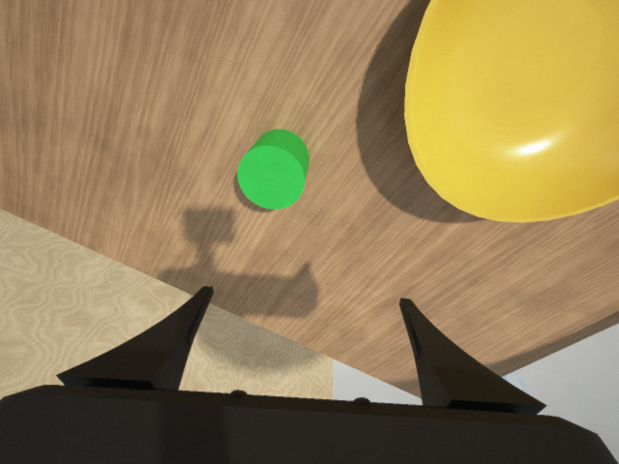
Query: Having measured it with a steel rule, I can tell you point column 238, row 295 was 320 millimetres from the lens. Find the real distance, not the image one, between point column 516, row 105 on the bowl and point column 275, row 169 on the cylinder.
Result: 171 millimetres
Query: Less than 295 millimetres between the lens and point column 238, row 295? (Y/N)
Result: N
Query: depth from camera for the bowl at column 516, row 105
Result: 188 millimetres
